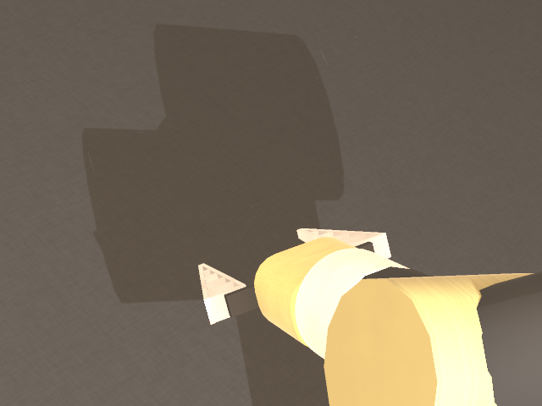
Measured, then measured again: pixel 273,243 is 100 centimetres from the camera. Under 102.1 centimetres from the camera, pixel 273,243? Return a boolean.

true

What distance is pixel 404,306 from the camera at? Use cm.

51.5 centimetres

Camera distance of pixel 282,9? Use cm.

123.9 centimetres

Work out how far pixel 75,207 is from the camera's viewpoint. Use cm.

94 centimetres

